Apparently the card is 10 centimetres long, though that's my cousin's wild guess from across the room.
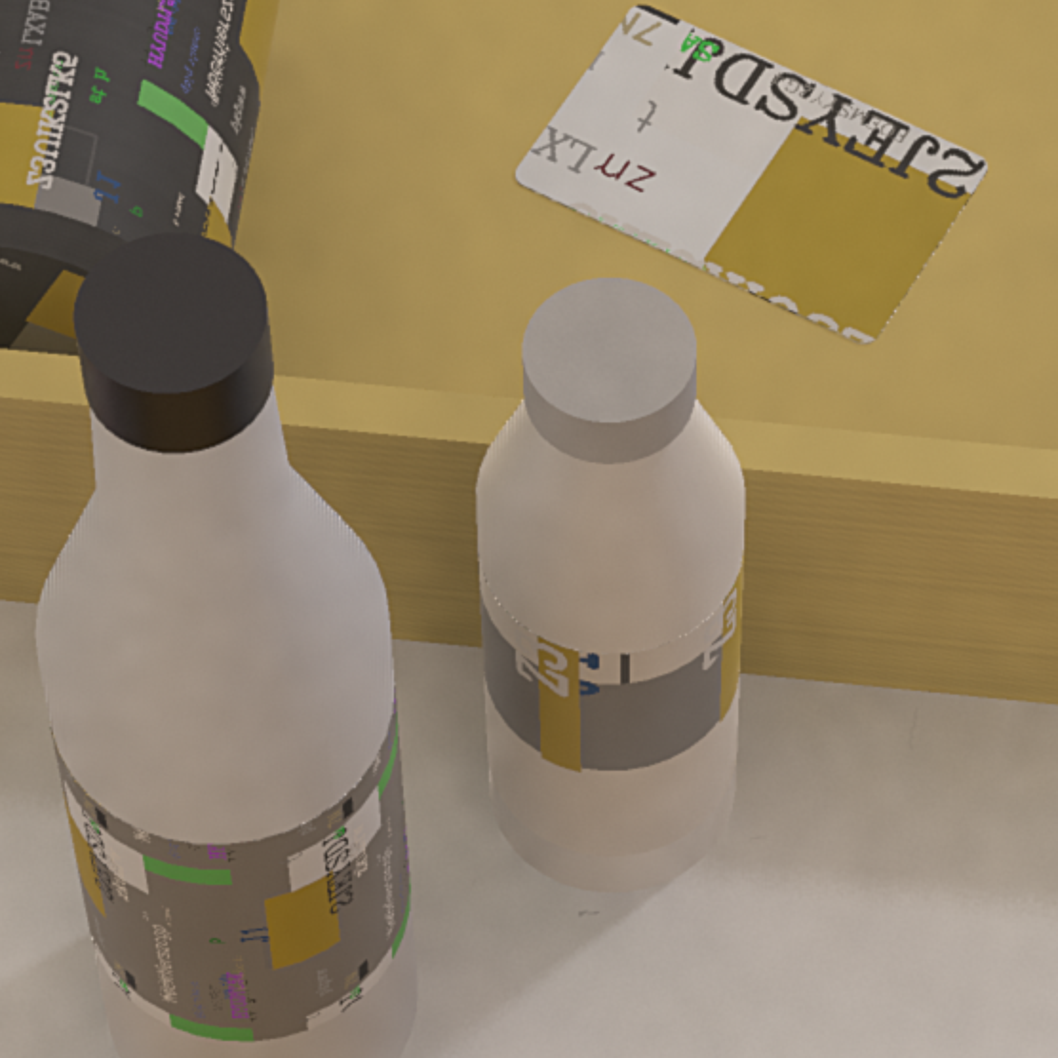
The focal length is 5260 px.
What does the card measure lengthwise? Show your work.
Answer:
Distance from the camera: about 110.3 cm
Endpoints: (575, 89), (932, 256)
Size in the image = sqrt((932 - 575)^2 + (256 - 89)^2) = 394 px
True size = distance from the camera * size in the image / focal length = 110.3 * 394 / 5260 = 8.3 cm
